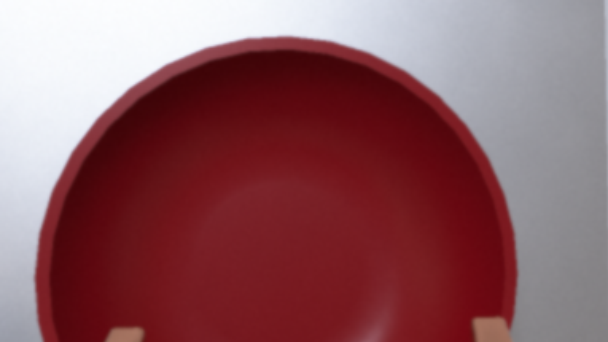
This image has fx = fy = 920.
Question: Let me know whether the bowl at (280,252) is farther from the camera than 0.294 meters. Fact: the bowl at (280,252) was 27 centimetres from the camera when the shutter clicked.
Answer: No.

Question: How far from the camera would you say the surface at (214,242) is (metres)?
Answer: The surface at (214,242) has a depth from the camera of 0.268 meters.

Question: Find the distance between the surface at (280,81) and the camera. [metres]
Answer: Measured from the camera, the surface at (280,81) is 0.256 meters away.

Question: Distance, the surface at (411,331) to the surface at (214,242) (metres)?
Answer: Going straight from the surface at (411,331) to the surface at (214,242) covers 0.063 meters.

